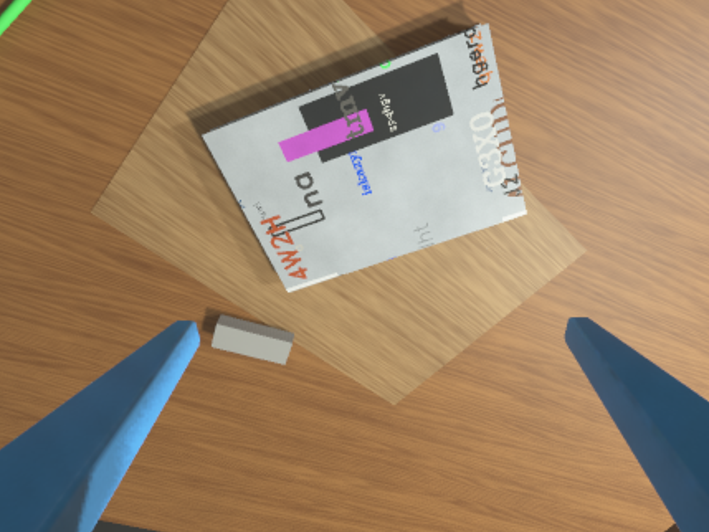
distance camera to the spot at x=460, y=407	404 millimeters
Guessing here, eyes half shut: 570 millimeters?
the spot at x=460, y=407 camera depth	404 millimeters
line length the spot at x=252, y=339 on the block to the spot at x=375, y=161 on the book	177 millimeters
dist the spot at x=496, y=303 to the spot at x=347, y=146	179 millimeters
